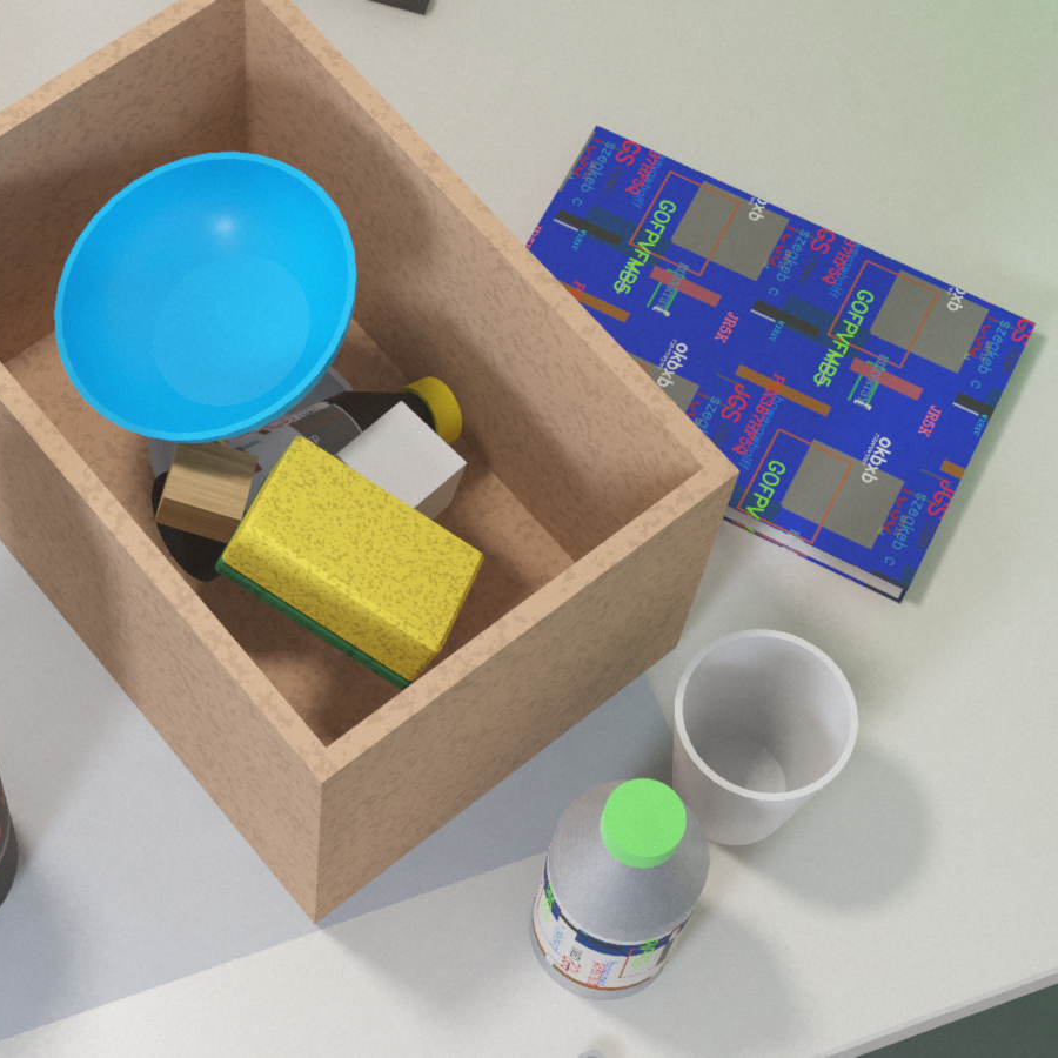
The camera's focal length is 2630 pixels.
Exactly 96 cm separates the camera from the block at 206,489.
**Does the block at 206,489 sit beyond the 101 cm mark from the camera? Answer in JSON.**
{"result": false}

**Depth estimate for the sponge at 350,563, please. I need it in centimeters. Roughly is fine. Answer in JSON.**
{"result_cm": 93}

